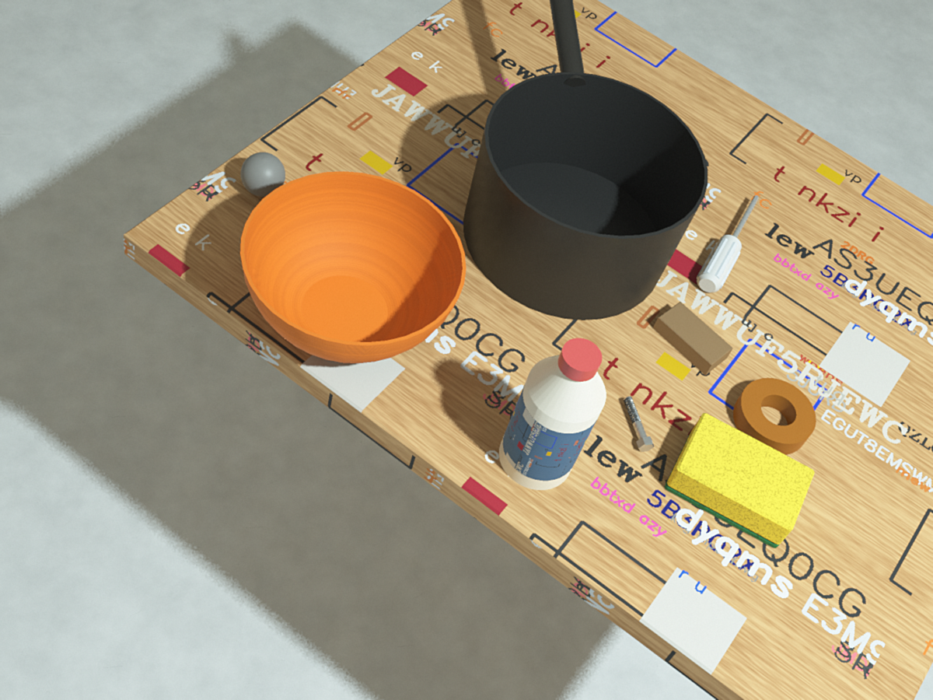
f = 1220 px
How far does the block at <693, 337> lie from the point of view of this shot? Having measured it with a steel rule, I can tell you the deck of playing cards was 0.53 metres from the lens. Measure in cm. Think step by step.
Actual size ≈ 6.7 cm
Opposite edges: (664, 312), (720, 363)
Apparent size = √((720 - 664)² + (363 - 312)²) = 76 px
Distance = focal length · actual size / apparent size = 1220 · 6.7 / 76 = 107.6 cm
